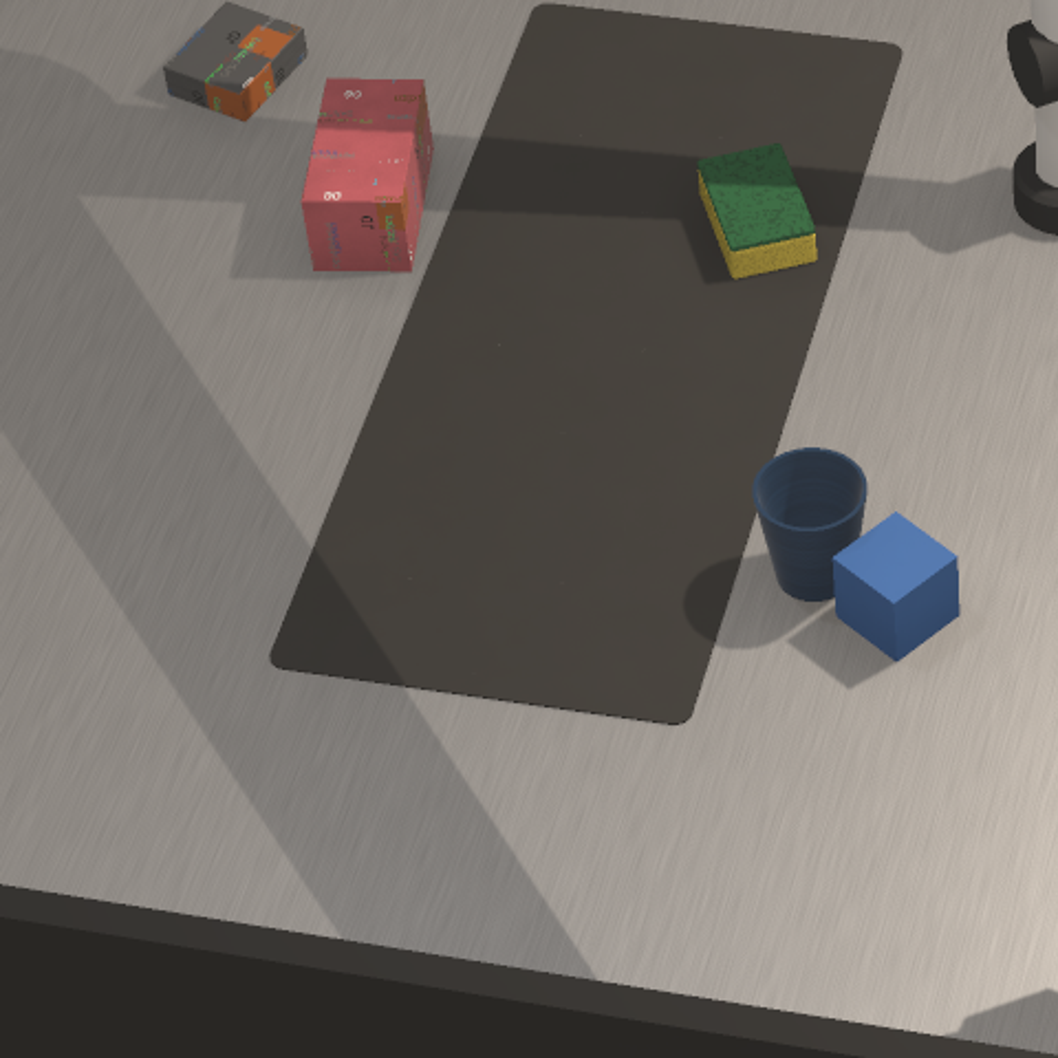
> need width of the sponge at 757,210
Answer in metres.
0.07 meters
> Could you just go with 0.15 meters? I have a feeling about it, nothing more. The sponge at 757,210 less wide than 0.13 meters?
yes
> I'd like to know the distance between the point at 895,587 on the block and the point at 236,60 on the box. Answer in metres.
0.75 meters
